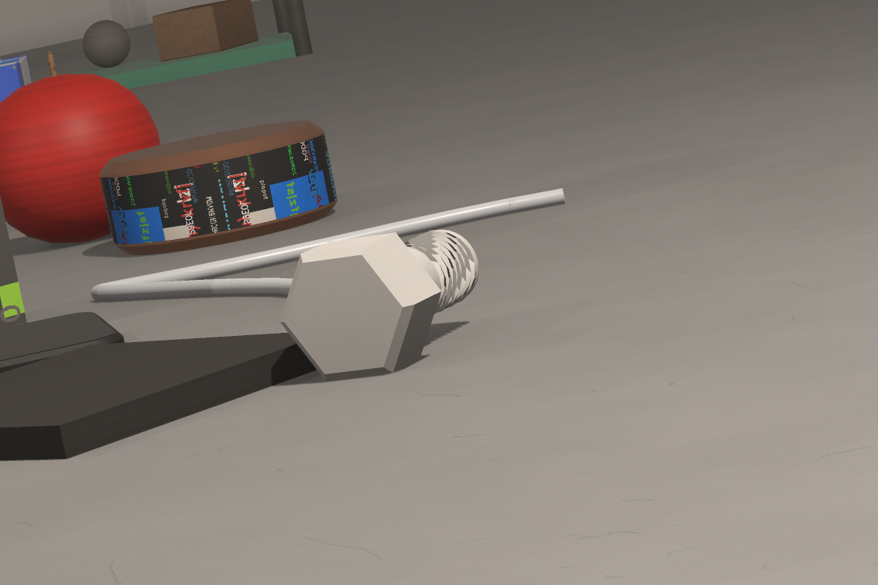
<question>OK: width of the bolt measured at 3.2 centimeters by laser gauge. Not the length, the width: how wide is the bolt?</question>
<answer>3.2 centimeters</answer>
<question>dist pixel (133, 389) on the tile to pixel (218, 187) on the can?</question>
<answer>approximately 36.3 centimeters</answer>
